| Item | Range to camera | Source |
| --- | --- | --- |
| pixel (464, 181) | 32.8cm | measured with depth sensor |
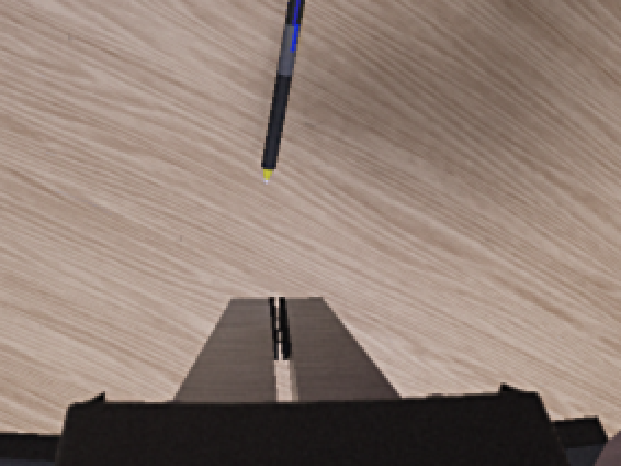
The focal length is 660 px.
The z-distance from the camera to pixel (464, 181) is 32.8cm.
